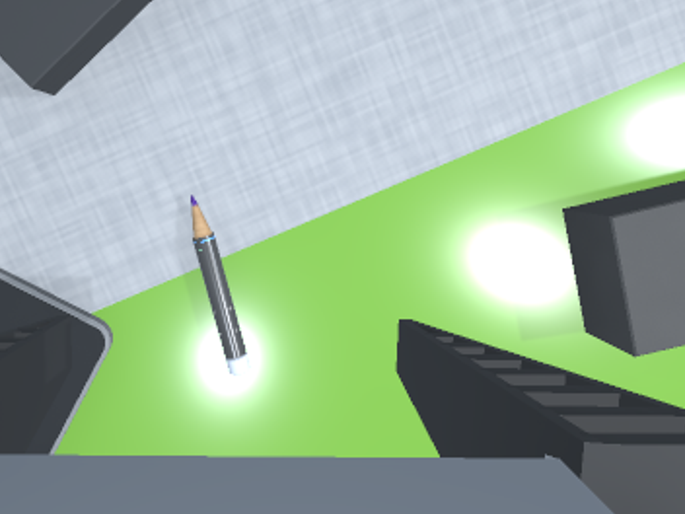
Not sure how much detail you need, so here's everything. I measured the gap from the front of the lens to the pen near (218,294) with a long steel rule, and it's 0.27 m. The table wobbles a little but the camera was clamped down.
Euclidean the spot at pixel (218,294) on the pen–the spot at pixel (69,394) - 0.11 m
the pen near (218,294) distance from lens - 0.27 m
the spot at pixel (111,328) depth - 0.27 m
